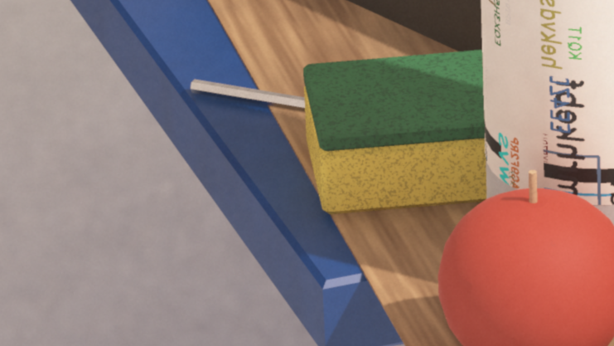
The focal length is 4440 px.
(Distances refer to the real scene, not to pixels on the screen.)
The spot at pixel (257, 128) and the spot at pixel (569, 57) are 0.2 metres apart.
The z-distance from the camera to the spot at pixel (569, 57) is 1.37 metres.
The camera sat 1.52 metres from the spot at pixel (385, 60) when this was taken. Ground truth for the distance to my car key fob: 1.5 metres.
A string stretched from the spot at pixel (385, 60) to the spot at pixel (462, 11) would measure 0.07 metres.
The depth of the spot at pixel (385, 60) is 1.52 metres.
